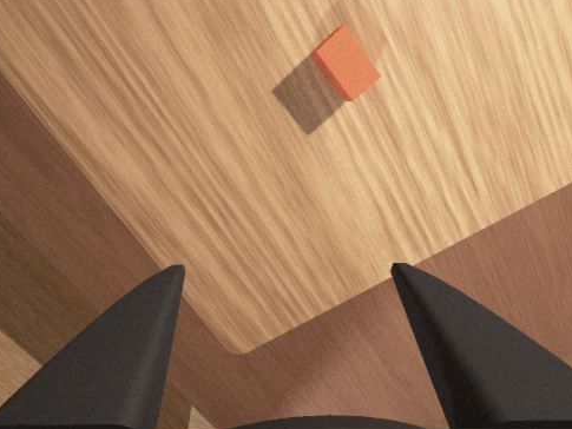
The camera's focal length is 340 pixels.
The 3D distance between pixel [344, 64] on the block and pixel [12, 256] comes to 55.5 centimetres.
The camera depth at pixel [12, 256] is 49.9 centimetres.
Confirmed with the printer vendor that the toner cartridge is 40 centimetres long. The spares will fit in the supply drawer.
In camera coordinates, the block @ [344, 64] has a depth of 26.3 centimetres.
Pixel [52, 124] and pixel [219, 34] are 15.6 centimetres apart.
